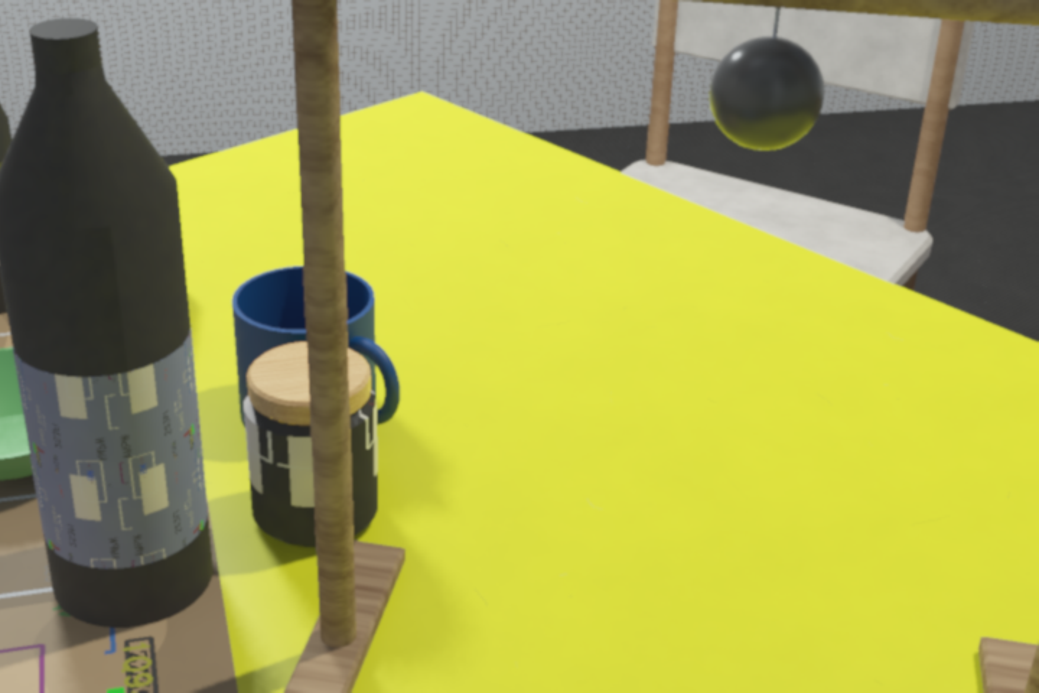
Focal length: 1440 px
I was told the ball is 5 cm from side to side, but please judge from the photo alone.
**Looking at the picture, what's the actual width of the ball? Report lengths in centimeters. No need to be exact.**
4

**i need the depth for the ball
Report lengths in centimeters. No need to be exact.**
53

